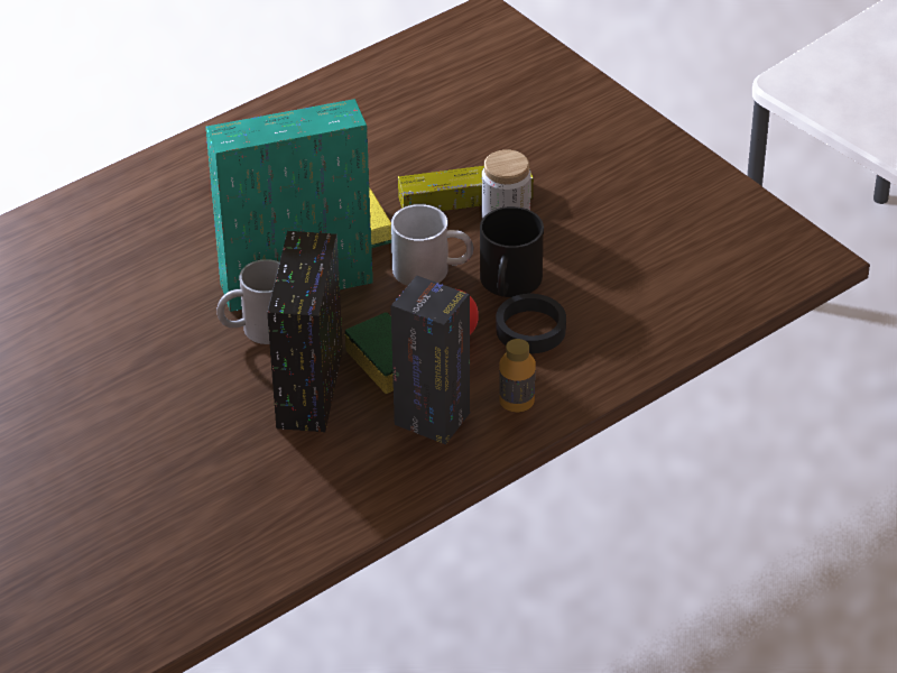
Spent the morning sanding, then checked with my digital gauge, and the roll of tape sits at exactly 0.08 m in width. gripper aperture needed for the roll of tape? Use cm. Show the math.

Real size = 8.0 cm (given)
Answer: 8.0 cm
